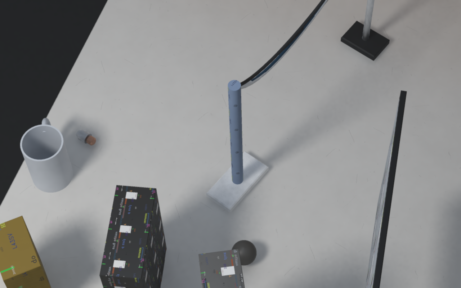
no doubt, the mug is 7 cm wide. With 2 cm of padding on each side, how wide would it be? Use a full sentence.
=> It works out to 11 cm.
